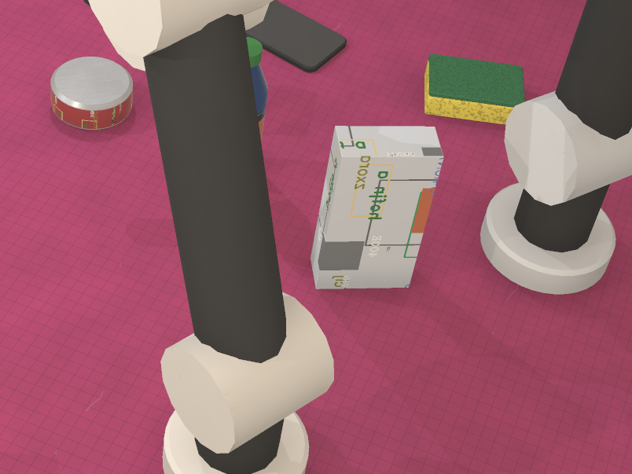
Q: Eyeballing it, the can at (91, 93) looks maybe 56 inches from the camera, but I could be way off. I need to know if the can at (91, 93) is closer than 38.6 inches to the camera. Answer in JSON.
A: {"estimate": false}
